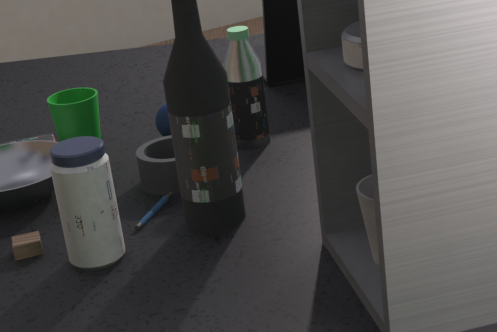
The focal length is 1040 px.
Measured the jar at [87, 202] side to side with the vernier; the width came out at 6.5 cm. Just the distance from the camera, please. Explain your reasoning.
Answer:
True span: about 6.5 cm (given)
Opposite edges: (58, 208), (116, 197)
Span in the image = sqrt((116 - 58)^2 + (208 - 197)^2) = 59 px
Distance = focal length * true span / span in the image = 1040 * 6.5 / 59 = 114.6 cm
